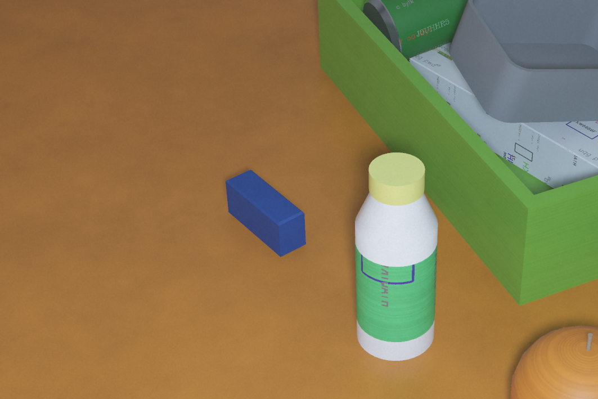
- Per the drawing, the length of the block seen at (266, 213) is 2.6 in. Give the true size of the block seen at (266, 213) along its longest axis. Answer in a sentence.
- That's given as 2.6 in.
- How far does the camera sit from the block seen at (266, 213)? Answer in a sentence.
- It's 31.9 in away.
